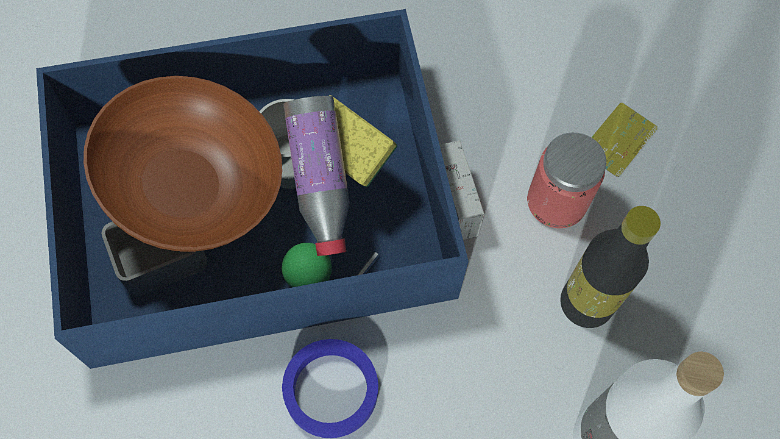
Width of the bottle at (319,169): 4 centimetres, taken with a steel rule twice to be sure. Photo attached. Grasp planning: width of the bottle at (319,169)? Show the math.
Physical span ≈ 4.0 cm (given)
There's nothing to calculate: the width is 4.0 cm.
